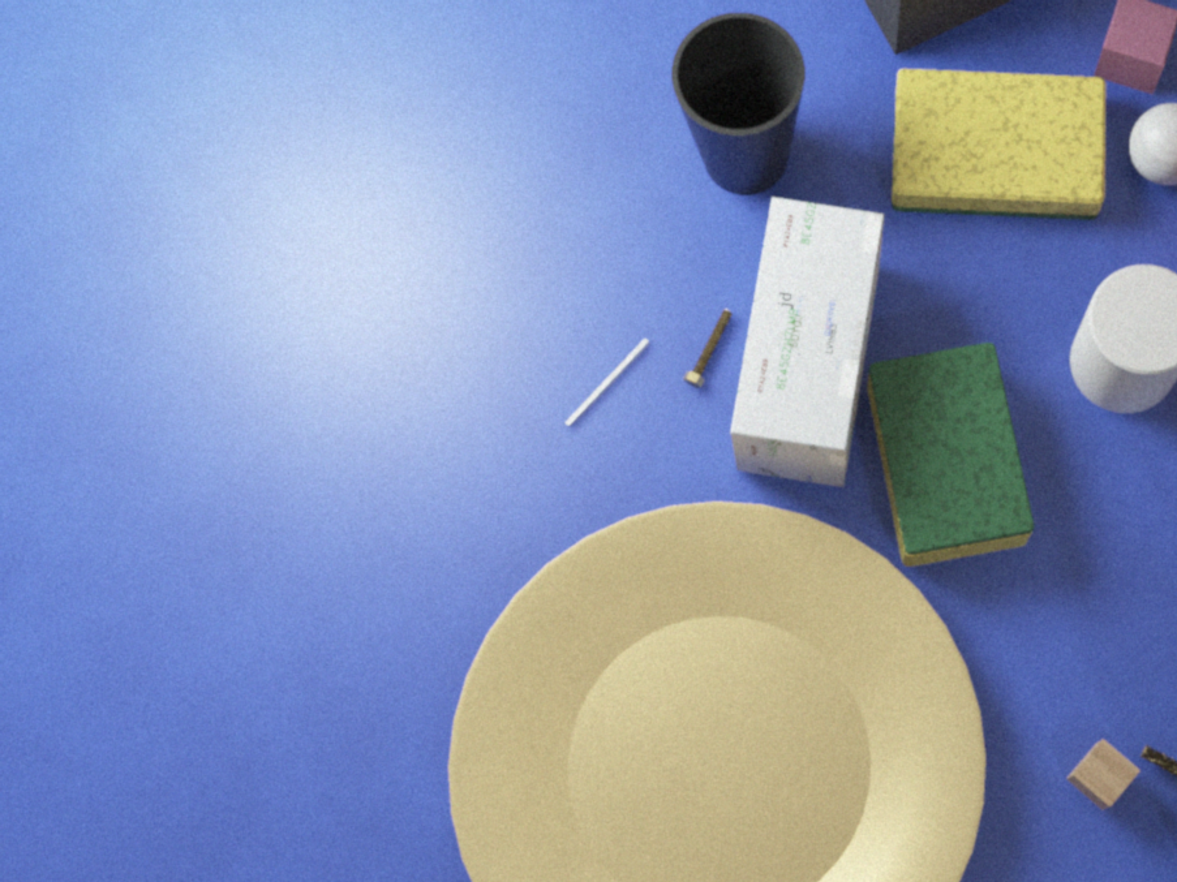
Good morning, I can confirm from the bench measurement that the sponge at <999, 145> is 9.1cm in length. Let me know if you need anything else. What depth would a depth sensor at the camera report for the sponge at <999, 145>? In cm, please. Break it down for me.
Real size ≈ 9.1 cm (from the question)
Endpoints: (895, 139), (1104, 149)
Size in the image = √((1104 - 895)² + (149 - 139)²) = 209 px
Focal length ≈ 1750 px
Depth = focal length × real size / size in the image = 1750 × 9.1 / 209 = 76.2 cm
